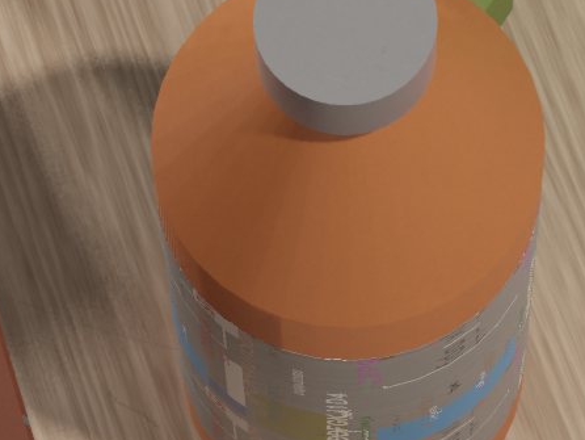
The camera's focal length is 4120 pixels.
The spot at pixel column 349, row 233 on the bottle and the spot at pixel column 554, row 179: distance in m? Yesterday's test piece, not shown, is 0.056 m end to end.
0.158 m

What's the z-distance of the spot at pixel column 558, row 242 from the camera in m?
That's 0.841 m.

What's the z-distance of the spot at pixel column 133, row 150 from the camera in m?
Around 0.85 m.

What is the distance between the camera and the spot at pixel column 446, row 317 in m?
Maybe 0.715 m.

